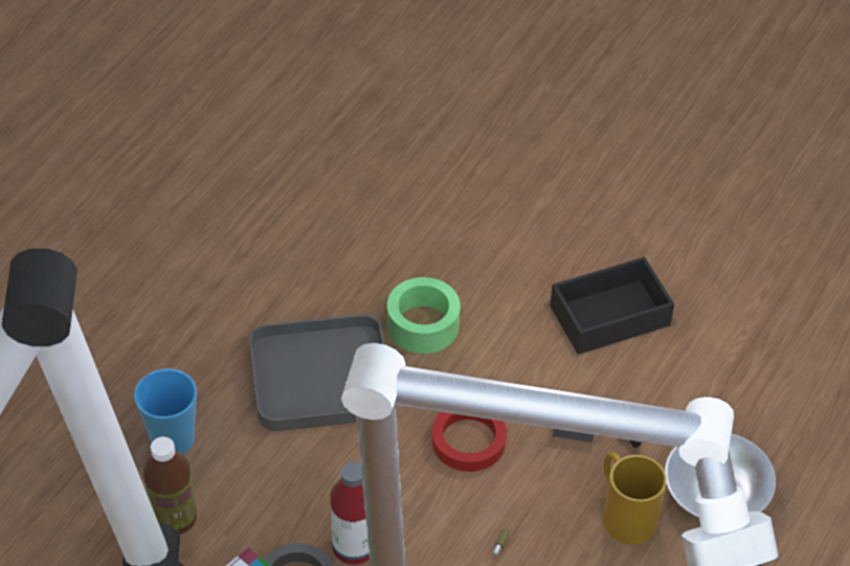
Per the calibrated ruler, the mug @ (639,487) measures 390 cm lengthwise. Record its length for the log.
That 390 cm doesn't fit this picture. I'd estimate 12 cm.

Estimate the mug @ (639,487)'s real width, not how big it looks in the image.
Approximately 8 cm

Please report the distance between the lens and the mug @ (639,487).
Approximately 254 cm

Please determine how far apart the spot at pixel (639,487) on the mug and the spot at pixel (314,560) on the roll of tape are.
Approximately 46 cm

